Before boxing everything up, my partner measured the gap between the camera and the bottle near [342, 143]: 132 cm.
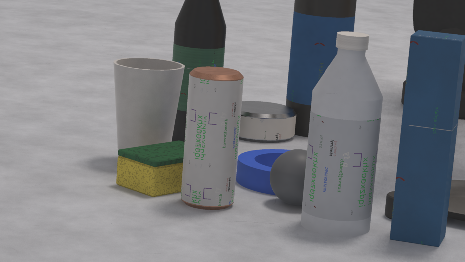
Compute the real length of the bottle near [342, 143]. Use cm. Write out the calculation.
Depth = 132.0 cm (from the question)
Endpoints: (334, 235), (353, 32)
Size in pixels = sqrt((353 - 334)^2 + (235 - 32)^2) = 204 px
Focal length: about 1420 px
Physical size = depth * size in pixels / focal length = 132.0 * 204 / 1420 = 19.0 cm
